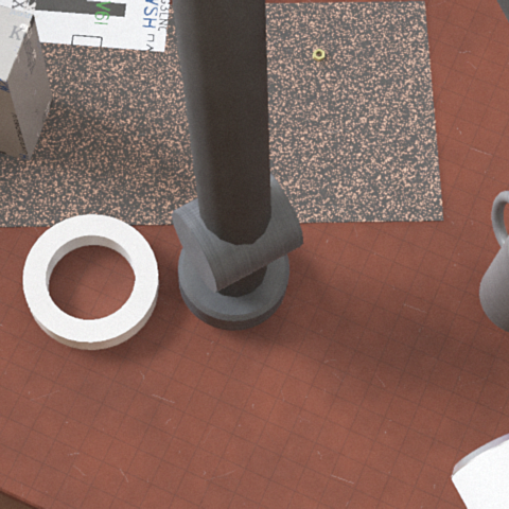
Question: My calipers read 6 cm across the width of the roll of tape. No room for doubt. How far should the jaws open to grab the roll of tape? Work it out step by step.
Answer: Physical span = 6.0 cm (given)
Answer: 6.0 cm
